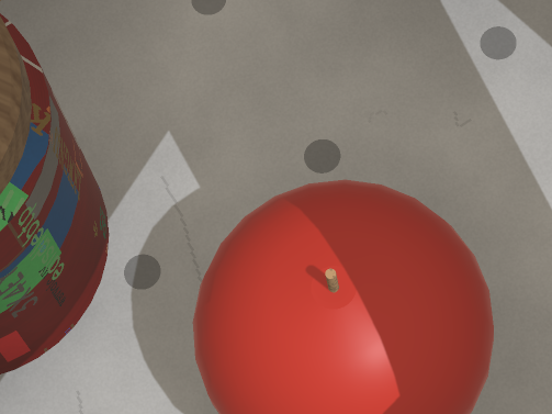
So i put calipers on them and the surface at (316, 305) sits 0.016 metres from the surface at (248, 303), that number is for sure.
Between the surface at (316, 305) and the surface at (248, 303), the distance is 0.016 metres.
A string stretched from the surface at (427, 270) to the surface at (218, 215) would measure 0.087 metres.
